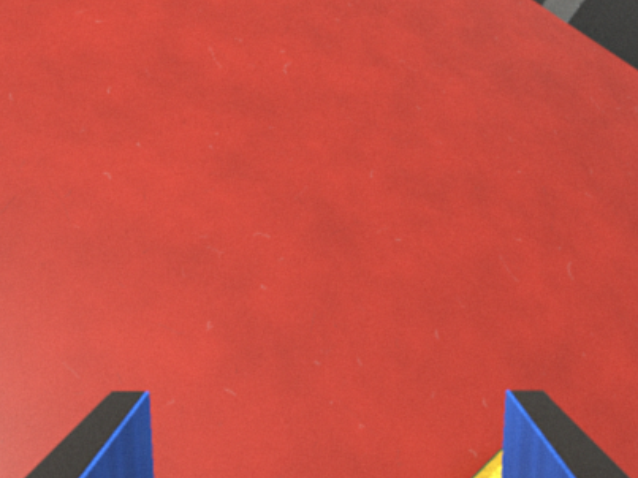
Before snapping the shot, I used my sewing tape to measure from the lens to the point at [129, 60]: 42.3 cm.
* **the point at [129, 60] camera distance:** 42.3 cm
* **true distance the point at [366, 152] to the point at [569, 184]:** 19.1 cm
